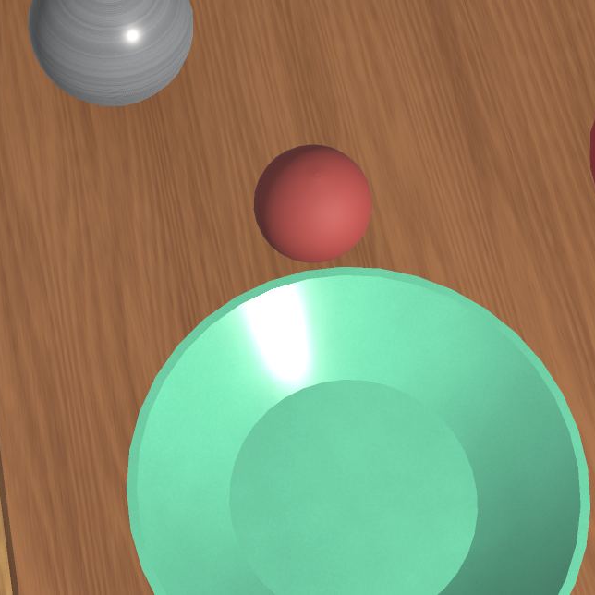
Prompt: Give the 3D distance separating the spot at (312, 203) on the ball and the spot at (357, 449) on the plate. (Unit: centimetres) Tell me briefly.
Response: 8 cm or so.

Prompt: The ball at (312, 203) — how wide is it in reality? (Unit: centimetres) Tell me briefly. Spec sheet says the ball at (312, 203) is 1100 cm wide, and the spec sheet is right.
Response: Roughly 3.9 cm. The 1100 cm figure must have the wrong number or unit.

